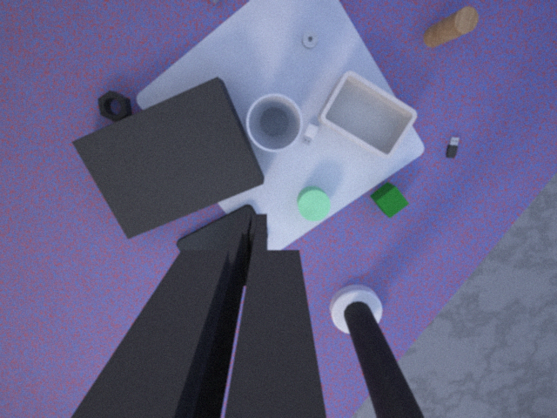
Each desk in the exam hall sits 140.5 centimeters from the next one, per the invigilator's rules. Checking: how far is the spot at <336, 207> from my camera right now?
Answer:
53.5 centimeters
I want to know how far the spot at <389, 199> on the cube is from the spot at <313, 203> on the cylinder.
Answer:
11.6 centimeters
